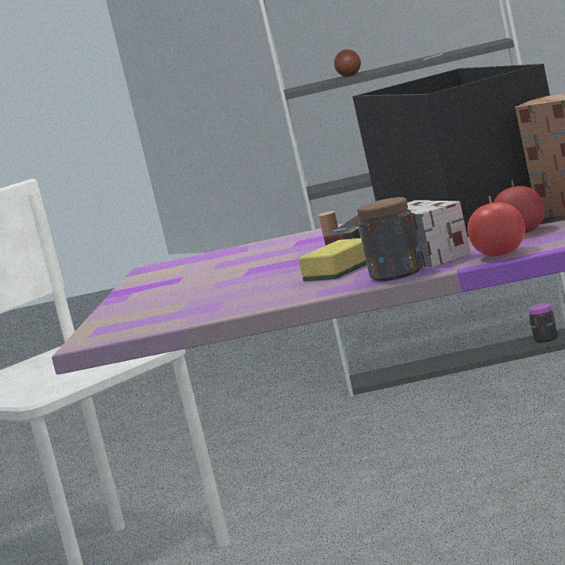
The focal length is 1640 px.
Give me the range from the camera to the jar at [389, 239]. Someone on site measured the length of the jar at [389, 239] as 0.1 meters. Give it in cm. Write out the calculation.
Actual span ≈ 10.0 cm (your figure)
Endpoints: (380, 200), (398, 279)
Apparent span = √((398 - 380)² + (279 - 200)²) = 81 px
Depth = focal length · actual span / apparent span = 1640 · 10.0 / 81 = 202.5 cm
